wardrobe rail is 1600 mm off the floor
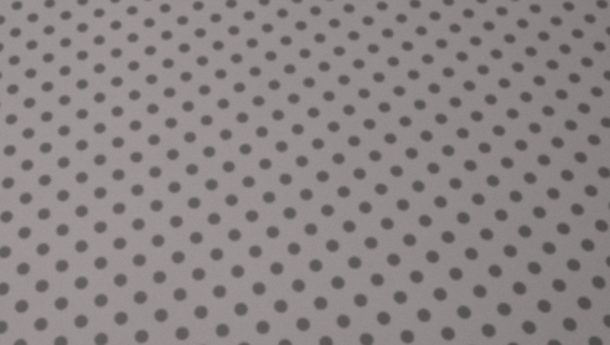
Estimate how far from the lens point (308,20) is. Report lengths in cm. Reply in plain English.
Relative to the camera, point (308,20) sits at a depth of 27.4 cm.
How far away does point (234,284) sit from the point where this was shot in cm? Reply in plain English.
The camera is separated from point (234,284) by 22.5 cm.
